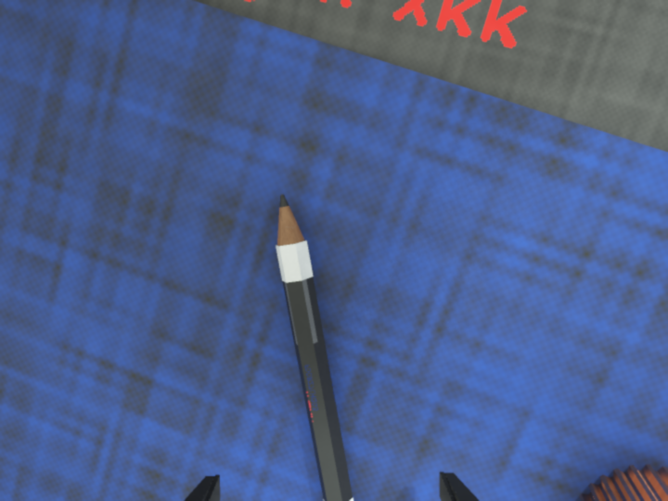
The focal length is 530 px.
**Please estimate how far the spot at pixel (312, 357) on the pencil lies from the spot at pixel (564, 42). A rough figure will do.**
It comes to 11 centimetres.

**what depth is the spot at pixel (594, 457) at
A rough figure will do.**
It's about 15 centimetres away.

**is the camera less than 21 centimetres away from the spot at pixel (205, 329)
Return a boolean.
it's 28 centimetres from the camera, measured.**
false

